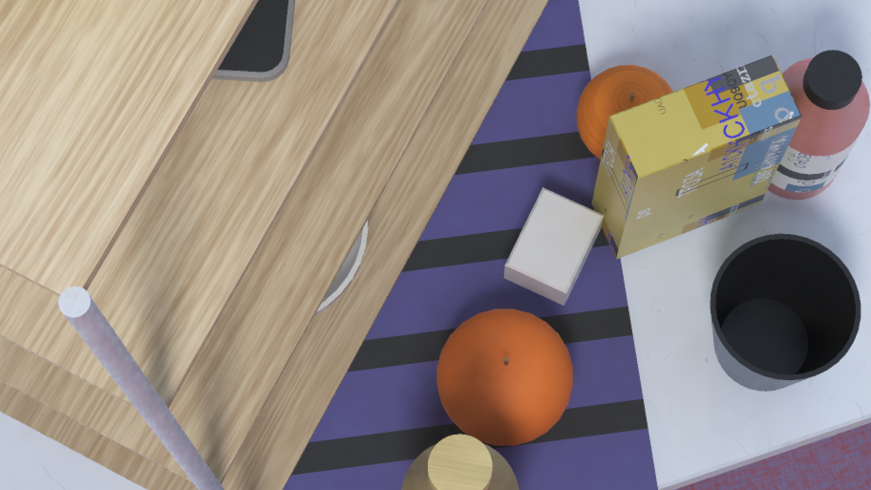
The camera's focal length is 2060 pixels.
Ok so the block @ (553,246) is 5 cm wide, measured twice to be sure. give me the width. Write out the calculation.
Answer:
Real size = 5.0 cm (your figure)
There's nothing to calculate: the width is 5.0 cm.
